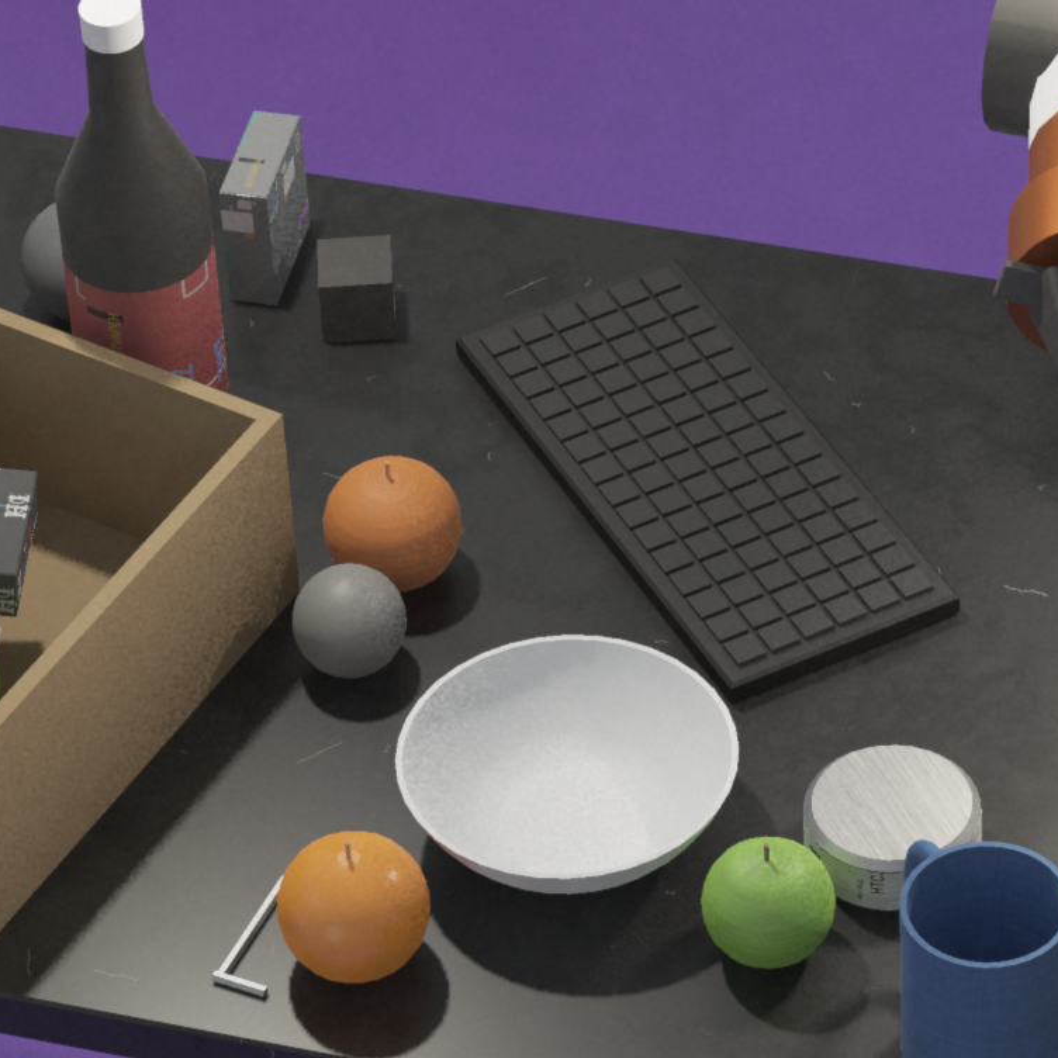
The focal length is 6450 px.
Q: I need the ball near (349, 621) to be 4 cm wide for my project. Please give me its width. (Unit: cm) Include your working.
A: Distance ~ 318.7 cm
Endpoints: (293, 621), (405, 621)
Apparent size = 405 - 293 = 112 px
Real size = distance * apparent size / focal length = 318.7 * 112 / 6450 = 5.5 cm
